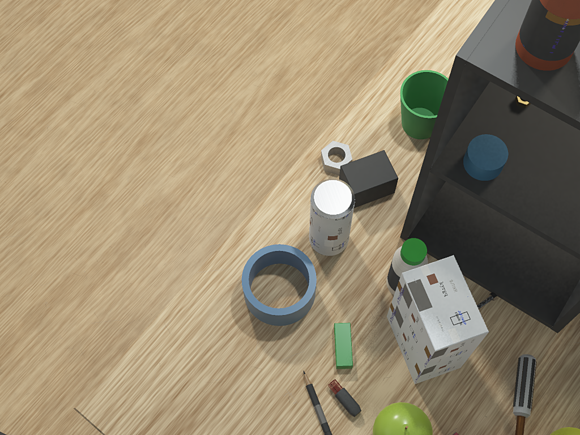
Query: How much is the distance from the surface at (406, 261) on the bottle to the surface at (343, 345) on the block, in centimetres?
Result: 14.3
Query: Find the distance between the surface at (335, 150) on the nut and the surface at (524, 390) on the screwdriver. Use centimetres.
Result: 40.2
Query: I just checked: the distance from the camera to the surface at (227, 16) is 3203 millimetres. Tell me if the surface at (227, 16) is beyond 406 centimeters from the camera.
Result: no
